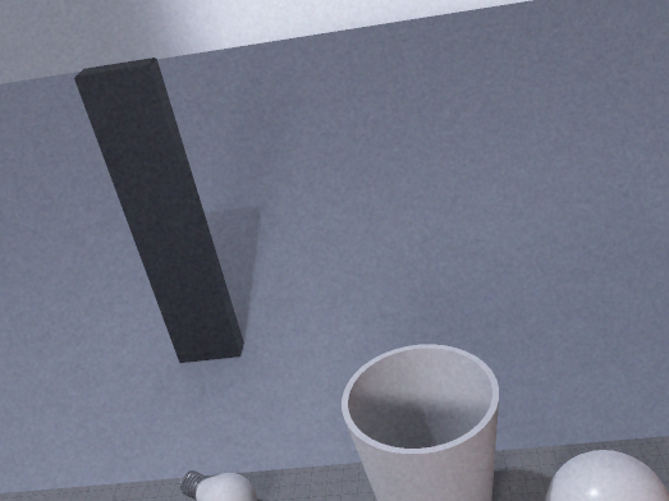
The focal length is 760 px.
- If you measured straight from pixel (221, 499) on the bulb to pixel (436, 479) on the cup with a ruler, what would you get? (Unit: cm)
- around 13.1 centimetres
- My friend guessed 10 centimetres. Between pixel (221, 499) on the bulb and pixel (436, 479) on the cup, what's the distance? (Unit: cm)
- around 13.1 centimetres
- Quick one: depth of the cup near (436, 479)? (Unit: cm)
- around 32.3 centimetres
